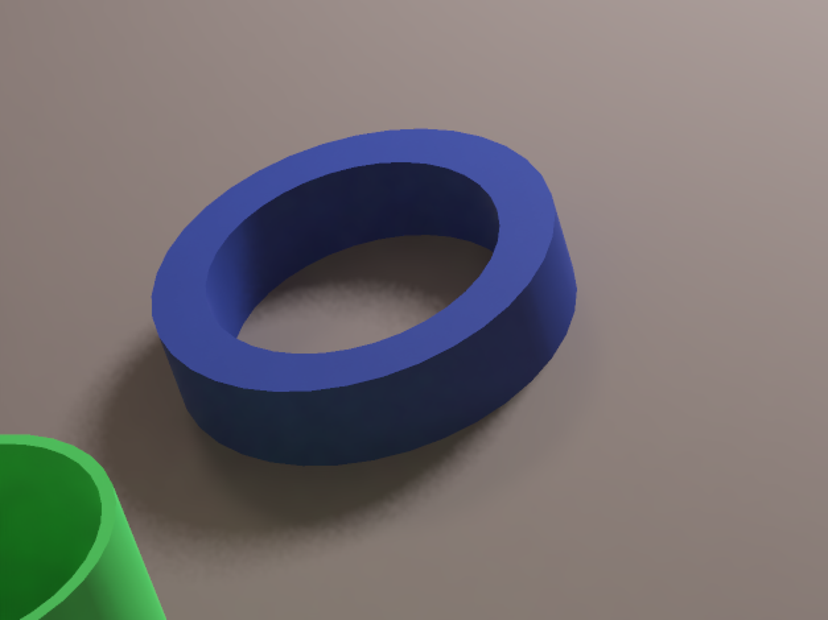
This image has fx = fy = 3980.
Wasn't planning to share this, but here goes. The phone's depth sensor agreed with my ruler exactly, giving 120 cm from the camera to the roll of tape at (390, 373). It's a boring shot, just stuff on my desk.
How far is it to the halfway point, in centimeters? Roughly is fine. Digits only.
60
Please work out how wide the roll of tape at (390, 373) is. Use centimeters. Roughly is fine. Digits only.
13
